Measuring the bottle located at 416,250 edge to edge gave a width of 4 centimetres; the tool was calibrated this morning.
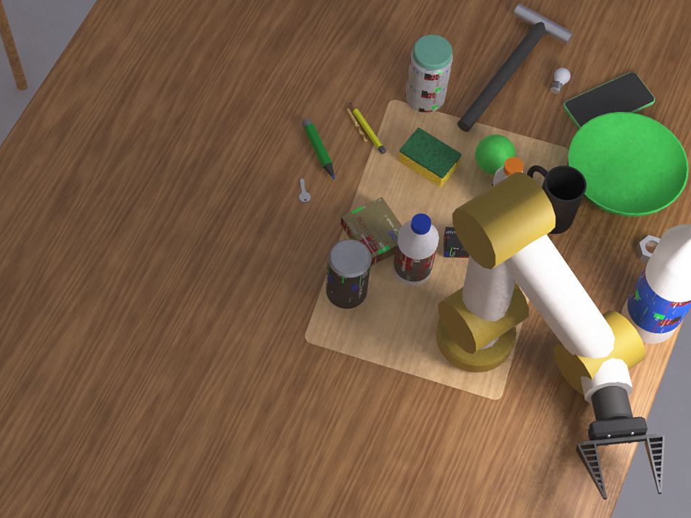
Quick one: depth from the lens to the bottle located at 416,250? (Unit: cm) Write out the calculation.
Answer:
Physical size = 4.0 cm (your figure)
Edges: (396, 245), (435, 253)
Size in pixels = √((435 − 396)² + (253 − 245)²) = 40 px
Focal length ≈ 1310 px
Distance from the camera = focal length × physical size ÷ size in pixels = 1310 × 4.0 ÷ 40 = 131.0 cm
